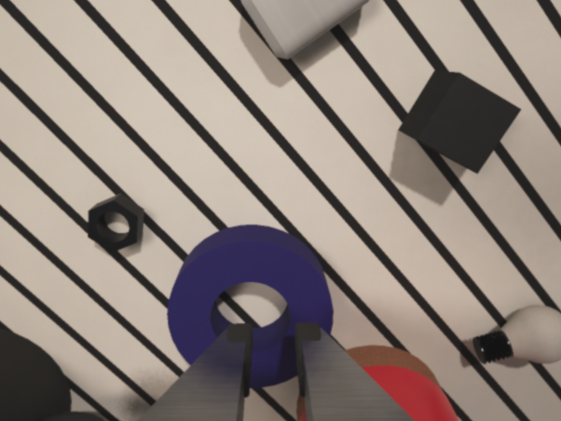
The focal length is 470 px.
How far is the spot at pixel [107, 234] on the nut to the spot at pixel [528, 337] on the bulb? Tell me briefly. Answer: It comes to 6.9 inches.
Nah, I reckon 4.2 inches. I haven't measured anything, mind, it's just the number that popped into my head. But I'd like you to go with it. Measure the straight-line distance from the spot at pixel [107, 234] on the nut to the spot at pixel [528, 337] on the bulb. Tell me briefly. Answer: About 6.9 inches.
